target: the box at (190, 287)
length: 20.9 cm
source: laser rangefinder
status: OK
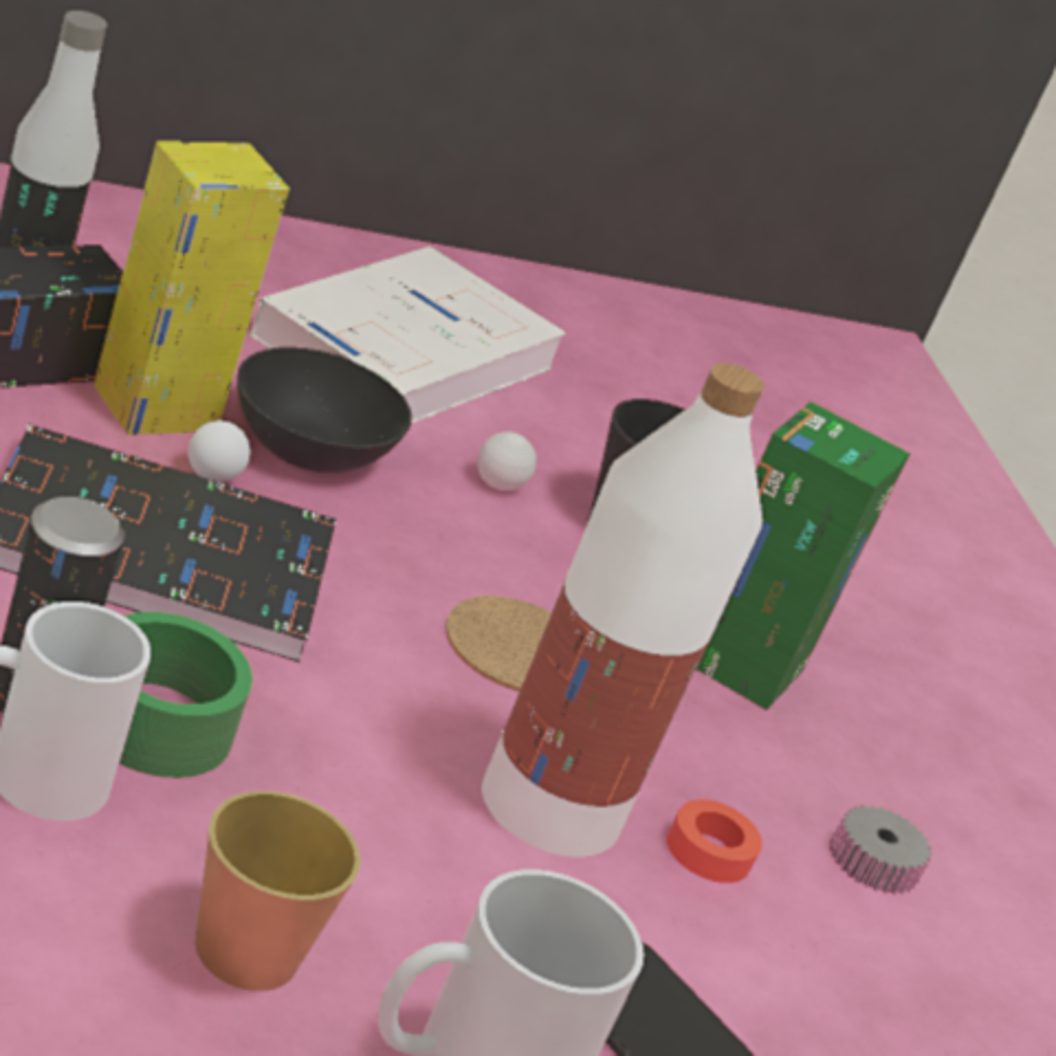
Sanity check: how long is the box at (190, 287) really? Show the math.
Real size ≈ 20.9 cm (your figure)
No estimate is needed, so the answer is 20.9 cm.
